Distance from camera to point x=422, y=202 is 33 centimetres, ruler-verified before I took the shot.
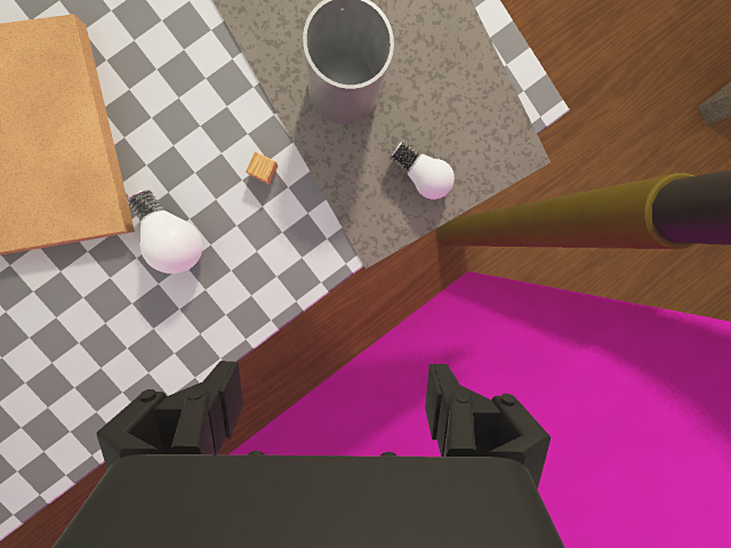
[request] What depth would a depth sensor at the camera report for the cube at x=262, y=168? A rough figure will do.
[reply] ~30 centimetres
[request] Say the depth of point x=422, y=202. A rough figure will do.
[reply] 33 centimetres
